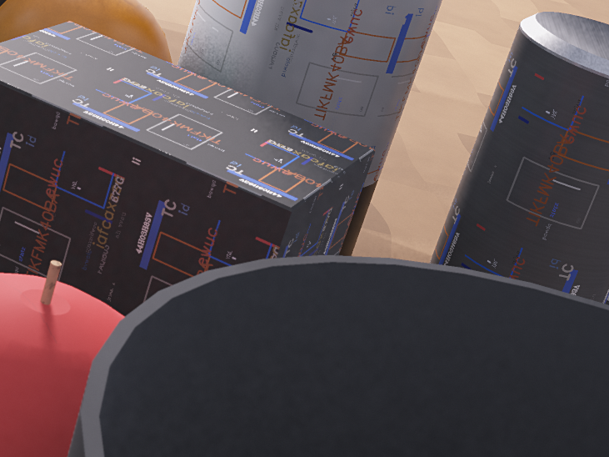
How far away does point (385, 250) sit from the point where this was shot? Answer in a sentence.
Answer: The camera sees point (385, 250) at a depth of 67.6 centimeters.
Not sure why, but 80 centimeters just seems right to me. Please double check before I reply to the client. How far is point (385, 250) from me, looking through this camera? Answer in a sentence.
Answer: Along the camera's viewing axis, point (385, 250) is 67.6 centimeters out.
